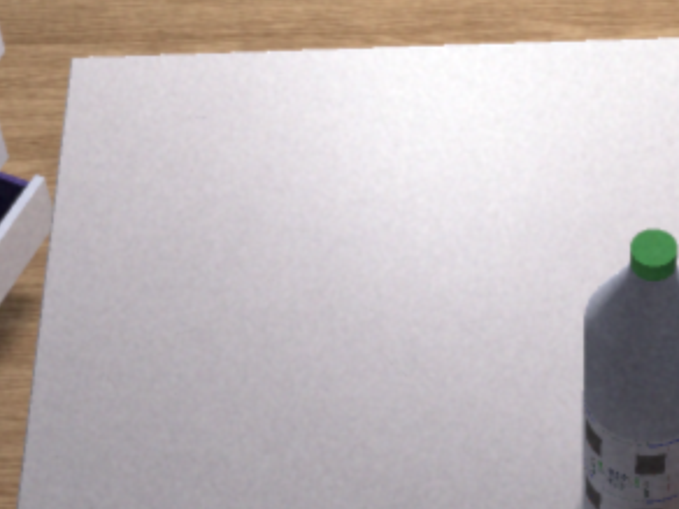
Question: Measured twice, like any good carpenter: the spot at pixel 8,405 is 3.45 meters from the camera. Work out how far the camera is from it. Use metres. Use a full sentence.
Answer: The distance between the lens and the spot at pixel 8,405 is 3.45 meters.

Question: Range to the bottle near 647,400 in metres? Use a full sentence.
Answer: Relative to the camera, the bottle near 647,400 sits at a depth of 1.92 meters.

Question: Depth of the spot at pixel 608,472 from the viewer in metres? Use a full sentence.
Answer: The depth of the spot at pixel 608,472 is 2.04 meters.

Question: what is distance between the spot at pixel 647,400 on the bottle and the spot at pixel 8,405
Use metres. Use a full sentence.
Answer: Taking depth into account, the spot at pixel 647,400 on the bottle and the spot at pixel 8,405 are 1.7 meters apart.

